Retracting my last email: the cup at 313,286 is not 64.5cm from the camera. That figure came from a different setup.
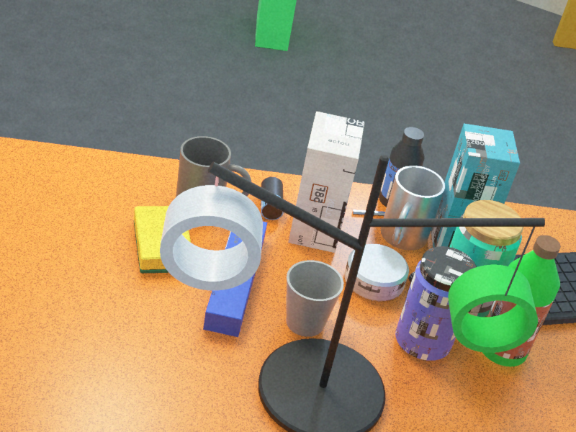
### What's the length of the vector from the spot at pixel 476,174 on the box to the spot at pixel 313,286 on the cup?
approximately 26.7cm

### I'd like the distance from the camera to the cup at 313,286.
approximately 126.9cm

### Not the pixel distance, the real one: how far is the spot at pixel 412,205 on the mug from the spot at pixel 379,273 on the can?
approximately 11.5cm

